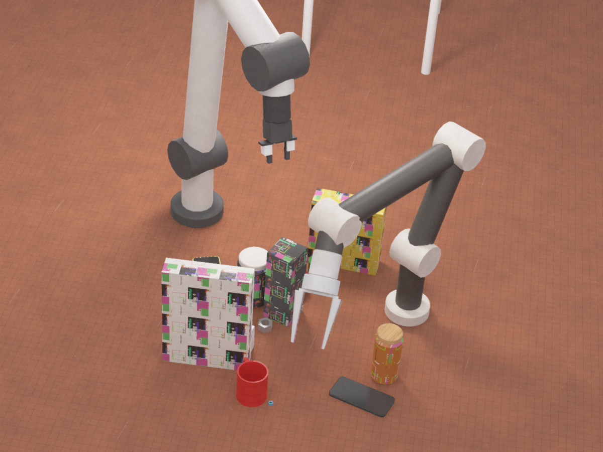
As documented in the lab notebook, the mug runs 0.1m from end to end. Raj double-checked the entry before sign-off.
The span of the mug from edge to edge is 0.07m.
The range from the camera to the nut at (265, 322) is 3.15m.
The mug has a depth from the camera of 2.9m.
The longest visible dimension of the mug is 0.1m.
